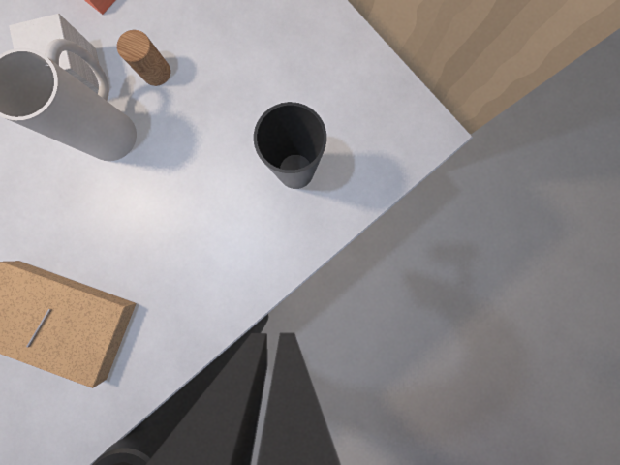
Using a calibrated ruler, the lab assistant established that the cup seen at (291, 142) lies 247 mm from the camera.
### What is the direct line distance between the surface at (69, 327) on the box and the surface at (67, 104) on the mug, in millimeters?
around 197 mm

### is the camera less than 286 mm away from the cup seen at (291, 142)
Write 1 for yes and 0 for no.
1

